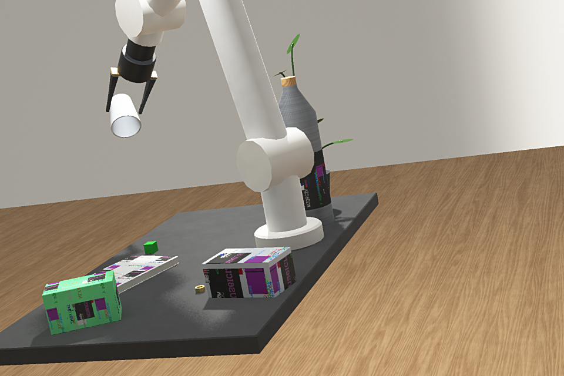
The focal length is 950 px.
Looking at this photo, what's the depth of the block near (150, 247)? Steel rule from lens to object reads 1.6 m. 1.6 m.
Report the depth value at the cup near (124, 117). 1.8 m.
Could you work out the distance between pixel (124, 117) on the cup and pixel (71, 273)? 2.42 m.
